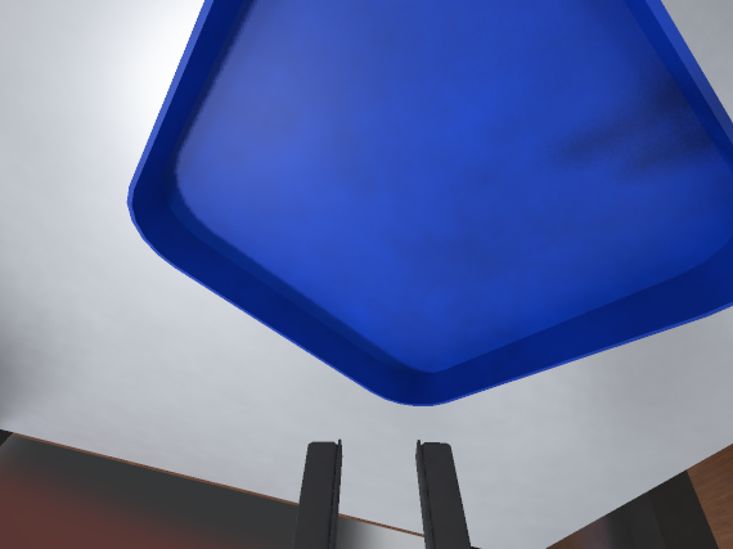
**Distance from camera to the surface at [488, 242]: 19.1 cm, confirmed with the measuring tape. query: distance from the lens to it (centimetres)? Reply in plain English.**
The surface at [488, 242] sits 19.1 cm from the camera.

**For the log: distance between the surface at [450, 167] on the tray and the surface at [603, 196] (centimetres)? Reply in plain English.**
Measured in 3D, the distance from the surface at [450, 167] on the tray to the surface at [603, 196] is 6.8 cm.

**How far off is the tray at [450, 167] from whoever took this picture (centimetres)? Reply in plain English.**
The distance between the lens and the tray at [450, 167] is 16.8 cm.

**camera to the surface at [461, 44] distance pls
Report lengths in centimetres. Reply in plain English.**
The distance between the lens and the surface at [461, 44] is 13.4 cm.

